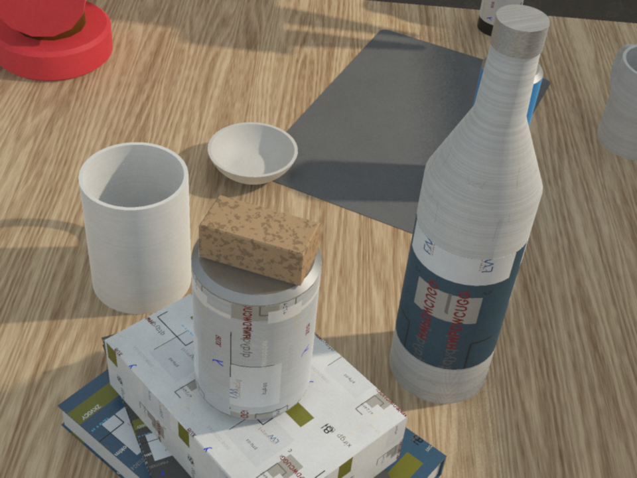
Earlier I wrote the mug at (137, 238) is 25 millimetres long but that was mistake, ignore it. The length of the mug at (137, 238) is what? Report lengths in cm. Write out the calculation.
Distance from the camera: about 72.8 cm
Opposite edges: (132, 142), (138, 313)
Size in pixels = sqrt((138 - 132)^2 + (313 - 142)^2) = 171 px
Focal length: about 930 px
Real size = distance from the camera * size in pixels / focal length = 72.8 * 171 / 930 = 13.4 cm
